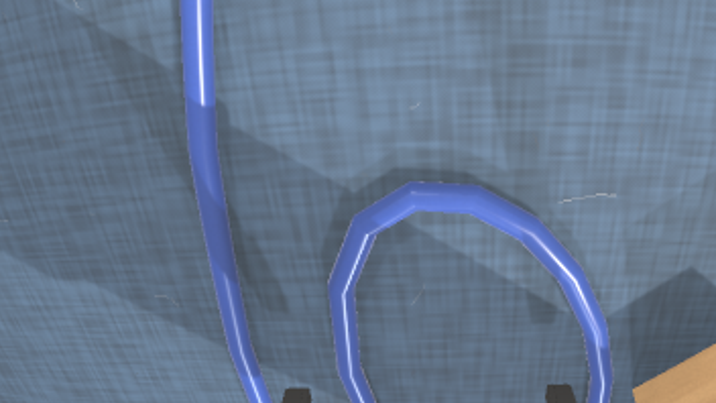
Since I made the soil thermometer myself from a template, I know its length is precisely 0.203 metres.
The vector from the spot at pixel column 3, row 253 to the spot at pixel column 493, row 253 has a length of 0.135 metres.
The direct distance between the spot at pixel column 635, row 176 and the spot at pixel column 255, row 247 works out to 0.089 metres.
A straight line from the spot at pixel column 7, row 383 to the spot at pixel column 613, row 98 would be 0.21 metres long.
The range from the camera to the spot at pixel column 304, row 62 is 0.125 metres.
